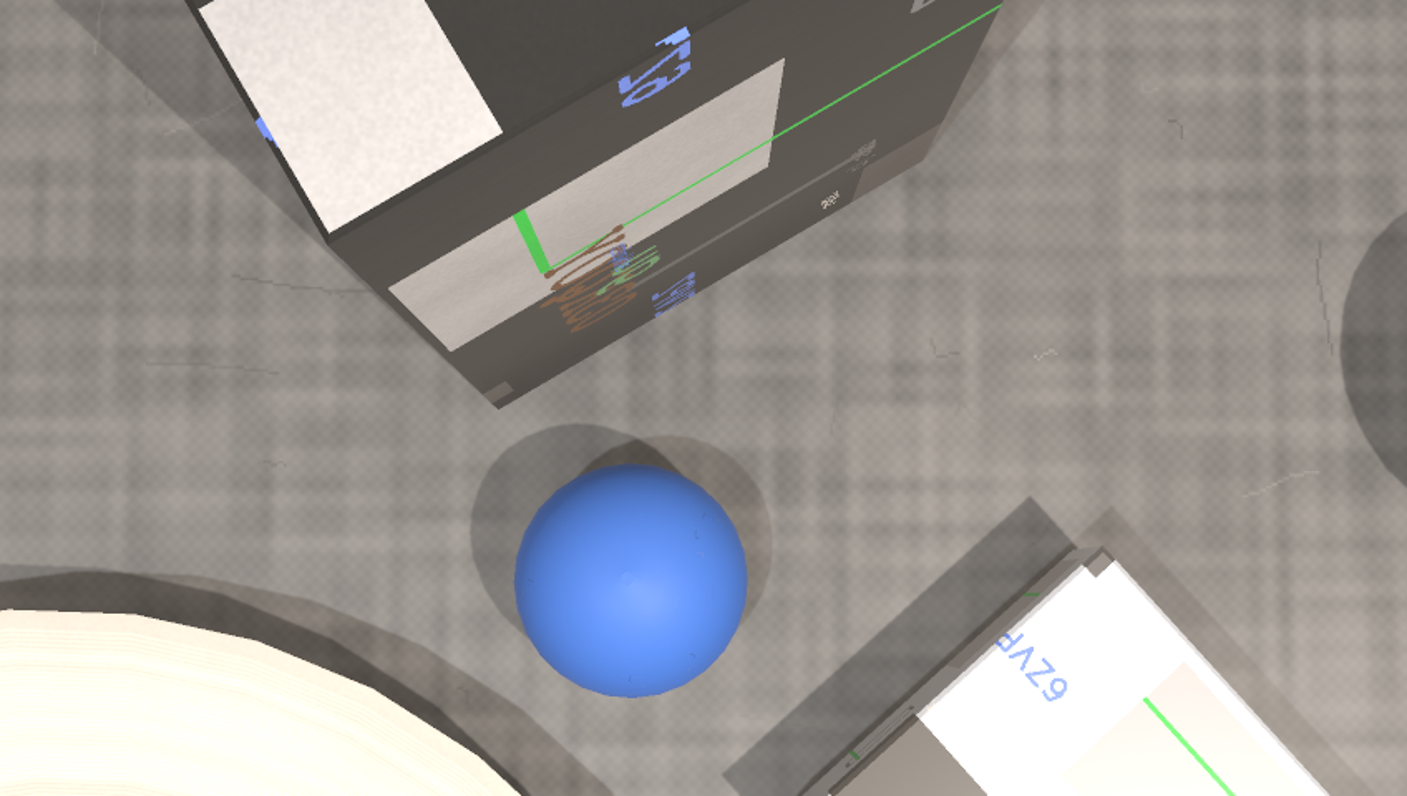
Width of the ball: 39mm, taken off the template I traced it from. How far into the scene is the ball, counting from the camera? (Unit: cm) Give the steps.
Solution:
Actual size ~ 3.9 cm, as given
Opposite edges: (548, 662), (713, 498)
Size in pixels = sqrt((713 - 548)**2 + (662 - 498)**2) = 233 px
Focal length ~ 2030 px
Depth = focal length * actual size / size in pixels = 2030 * 3.9 / 233 = 34.0 cm
